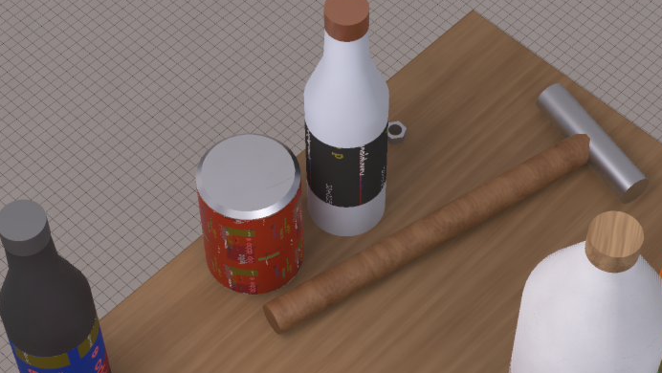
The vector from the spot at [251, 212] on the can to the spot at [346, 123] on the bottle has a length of 9 centimetres.
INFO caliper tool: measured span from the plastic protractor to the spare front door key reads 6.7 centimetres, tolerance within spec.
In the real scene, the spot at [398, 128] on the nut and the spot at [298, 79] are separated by 101.4 centimetres, point to point.
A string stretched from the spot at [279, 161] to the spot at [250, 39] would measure 121.1 centimetres.
